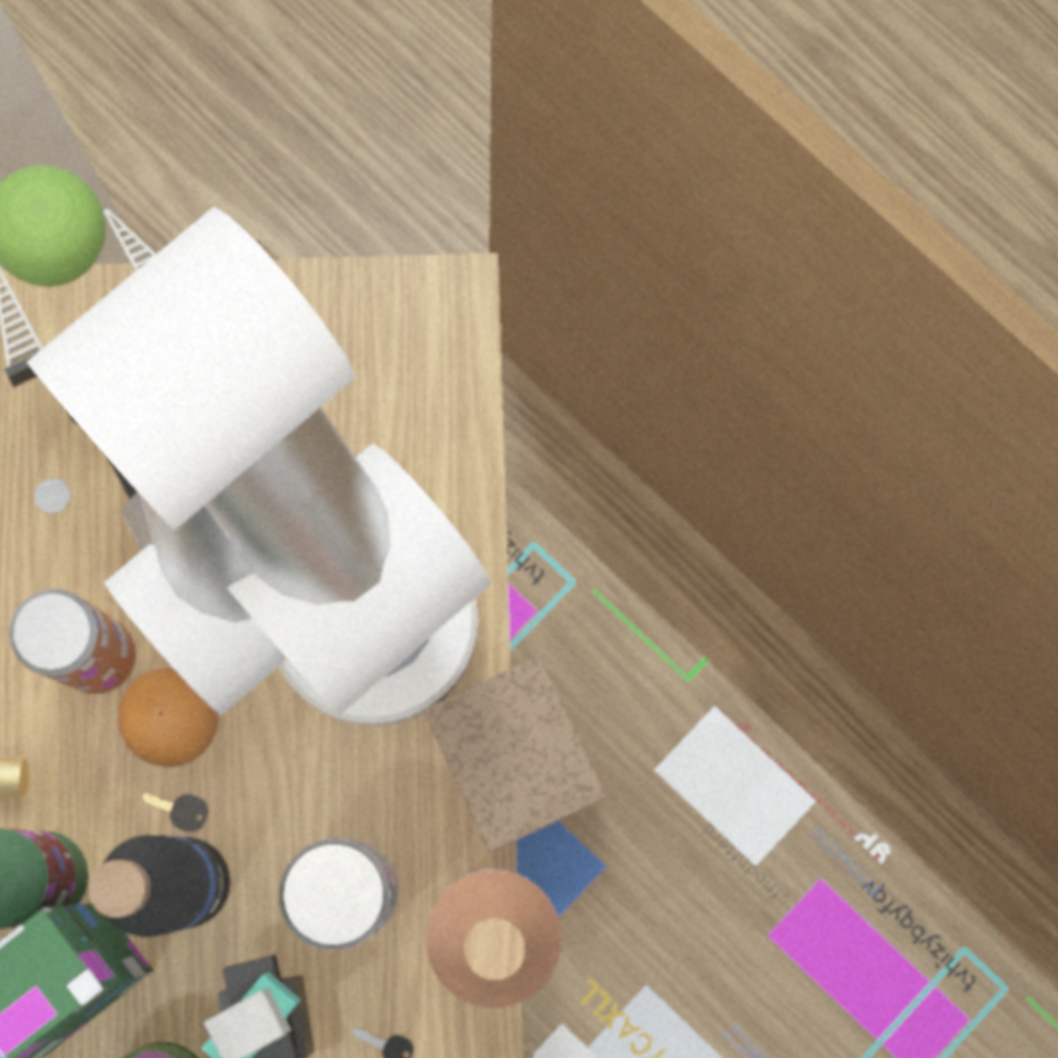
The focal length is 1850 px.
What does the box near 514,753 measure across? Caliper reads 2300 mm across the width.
It looks closer to 80 mm, so I'd double-check that 2300 mm.
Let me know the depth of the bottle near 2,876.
roughly 1051 mm
